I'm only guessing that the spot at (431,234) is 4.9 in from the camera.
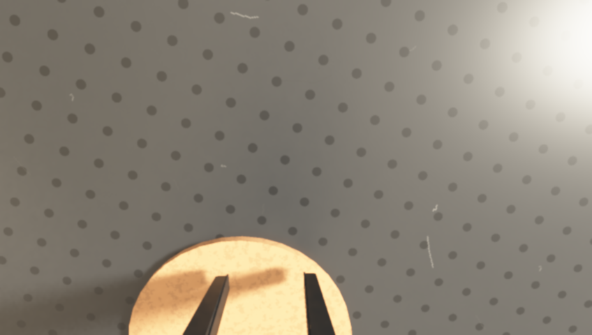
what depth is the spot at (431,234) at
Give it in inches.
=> 5.5
